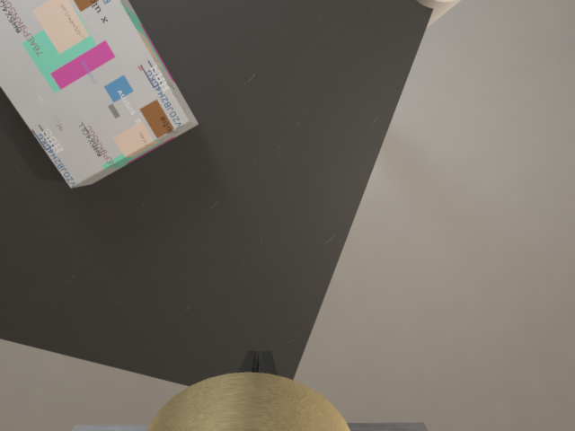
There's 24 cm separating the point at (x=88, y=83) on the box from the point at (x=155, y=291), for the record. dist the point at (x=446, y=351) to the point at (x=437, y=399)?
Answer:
roughly 23.3 cm
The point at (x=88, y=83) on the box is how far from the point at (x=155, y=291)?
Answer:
24 cm
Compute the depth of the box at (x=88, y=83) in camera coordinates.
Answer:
roughly 29.3 cm
